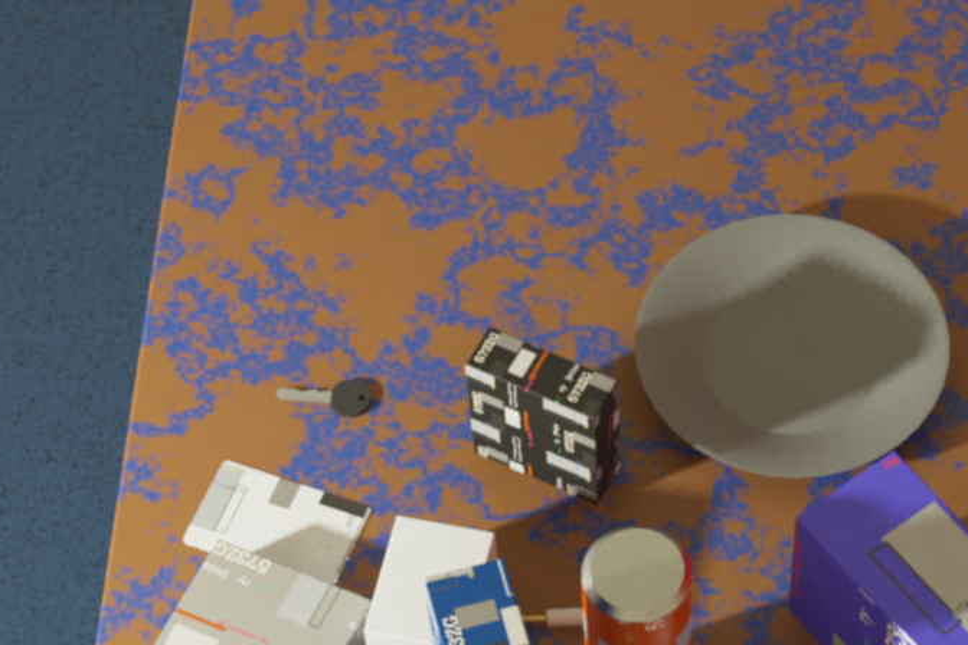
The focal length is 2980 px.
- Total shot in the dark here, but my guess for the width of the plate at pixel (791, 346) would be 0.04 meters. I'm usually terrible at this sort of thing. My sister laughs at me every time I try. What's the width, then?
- About 0.17 meters
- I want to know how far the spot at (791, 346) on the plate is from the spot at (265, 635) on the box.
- About 0.33 meters
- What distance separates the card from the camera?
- About 1.58 meters
